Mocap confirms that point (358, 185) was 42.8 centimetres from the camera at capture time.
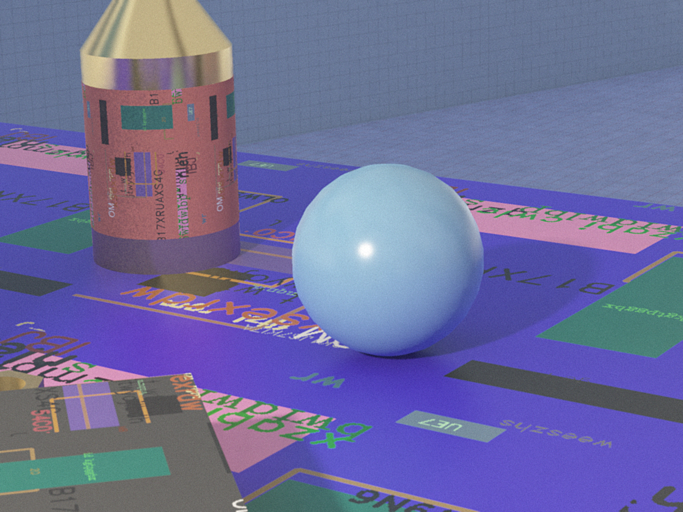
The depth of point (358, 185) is 42.8 centimetres.
